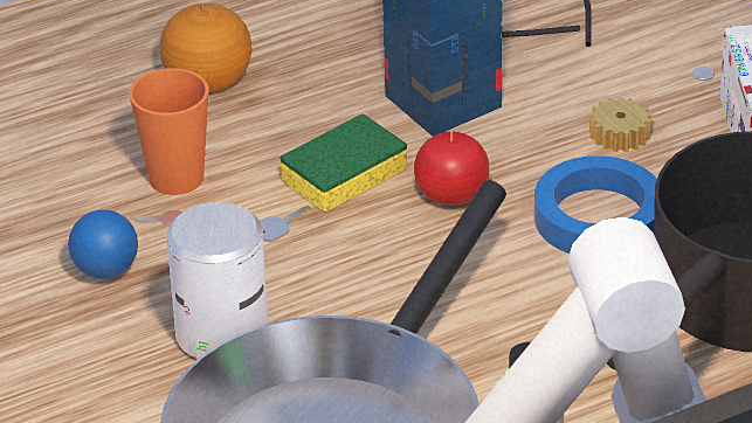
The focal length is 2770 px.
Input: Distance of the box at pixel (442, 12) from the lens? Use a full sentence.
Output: The camera is separated from the box at pixel (442, 12) by 2.35 meters.
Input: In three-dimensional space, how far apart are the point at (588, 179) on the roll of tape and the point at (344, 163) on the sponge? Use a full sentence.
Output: Between the point at (588, 179) on the roll of tape and the point at (344, 163) on the sponge, the distance is 0.21 meters.
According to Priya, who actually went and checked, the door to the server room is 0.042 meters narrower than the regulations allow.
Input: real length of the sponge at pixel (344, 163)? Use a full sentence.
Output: The true length of the sponge at pixel (344, 163), not its pixel size, is 0.1 meters.
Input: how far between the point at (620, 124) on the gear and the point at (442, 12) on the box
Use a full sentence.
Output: The distance from the point at (620, 124) on the gear to the point at (442, 12) on the box is 0.19 meters.
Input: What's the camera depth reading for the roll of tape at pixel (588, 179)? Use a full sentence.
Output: The camera is separated from the roll of tape at pixel (588, 179) by 2.36 meters.
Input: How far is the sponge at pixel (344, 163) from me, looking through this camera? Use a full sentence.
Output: The distance between the lens and the sponge at pixel (344, 163) is 2.35 meters.
